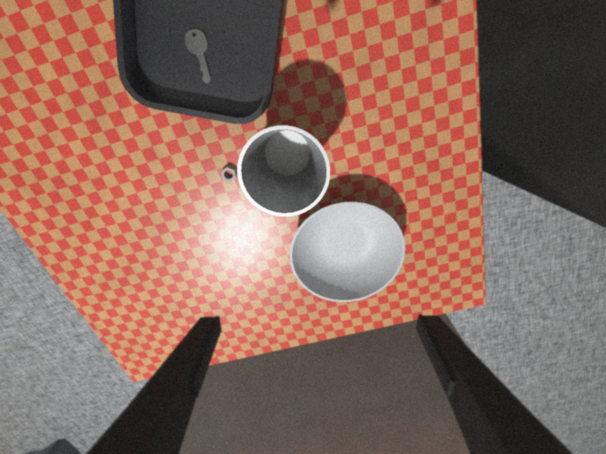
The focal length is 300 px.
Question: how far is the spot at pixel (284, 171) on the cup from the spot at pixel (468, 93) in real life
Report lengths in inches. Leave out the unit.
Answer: 8.8

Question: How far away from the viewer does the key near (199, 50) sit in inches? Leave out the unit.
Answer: 12.1

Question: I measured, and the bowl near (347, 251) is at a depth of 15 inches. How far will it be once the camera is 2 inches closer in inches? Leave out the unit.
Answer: 13

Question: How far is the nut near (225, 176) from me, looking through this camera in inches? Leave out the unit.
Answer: 13.3

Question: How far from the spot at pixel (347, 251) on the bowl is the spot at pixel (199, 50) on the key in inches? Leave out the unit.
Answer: 10.6

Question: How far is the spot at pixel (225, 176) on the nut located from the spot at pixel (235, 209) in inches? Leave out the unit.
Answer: 1.7

